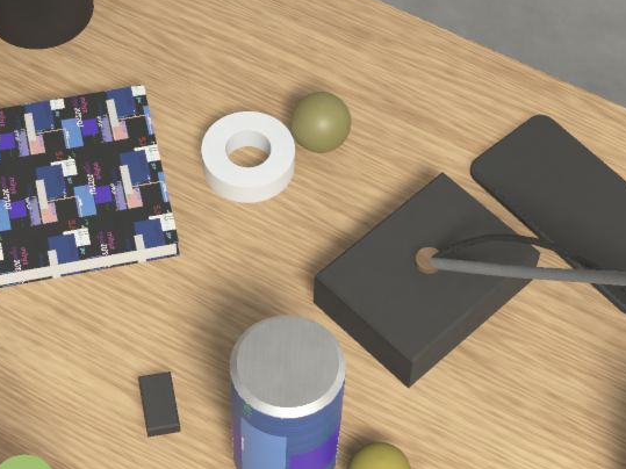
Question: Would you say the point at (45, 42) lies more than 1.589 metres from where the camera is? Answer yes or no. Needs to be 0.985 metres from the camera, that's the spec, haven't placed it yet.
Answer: No

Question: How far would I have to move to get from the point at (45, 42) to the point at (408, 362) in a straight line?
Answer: About 0.377 metres

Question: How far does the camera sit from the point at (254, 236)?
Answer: About 1.097 metres

